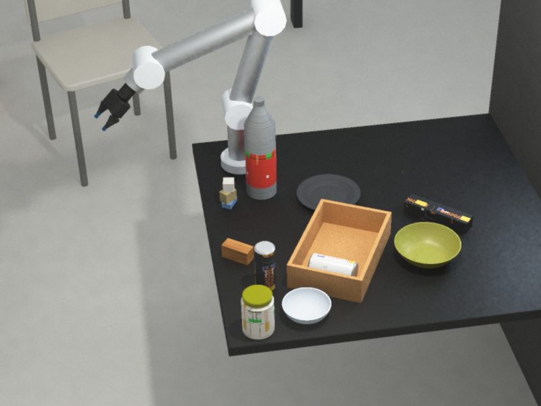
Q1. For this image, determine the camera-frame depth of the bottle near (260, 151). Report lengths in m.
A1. 3.14 meters

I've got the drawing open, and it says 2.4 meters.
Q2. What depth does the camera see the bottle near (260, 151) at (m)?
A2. 2.4 meters

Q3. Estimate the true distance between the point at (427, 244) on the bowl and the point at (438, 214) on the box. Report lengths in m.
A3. 0.08 meters

